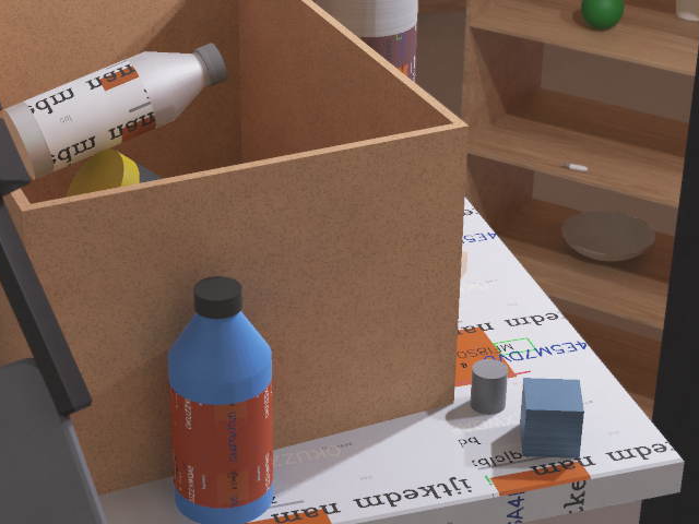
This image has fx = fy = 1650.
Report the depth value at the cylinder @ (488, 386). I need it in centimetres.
116.8
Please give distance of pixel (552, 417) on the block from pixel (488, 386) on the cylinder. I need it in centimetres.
6.4
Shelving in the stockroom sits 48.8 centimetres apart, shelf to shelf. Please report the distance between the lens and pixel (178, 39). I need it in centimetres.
140.5
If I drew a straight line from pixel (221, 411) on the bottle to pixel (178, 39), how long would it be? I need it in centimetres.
48.2
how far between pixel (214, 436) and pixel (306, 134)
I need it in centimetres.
37.1
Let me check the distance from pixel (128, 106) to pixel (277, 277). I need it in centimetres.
19.5
